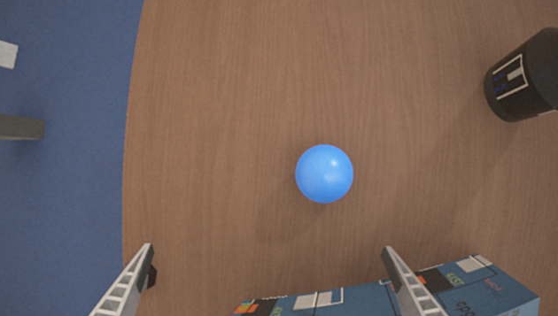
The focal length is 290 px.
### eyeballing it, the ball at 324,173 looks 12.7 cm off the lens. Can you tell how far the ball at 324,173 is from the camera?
16.1 cm.

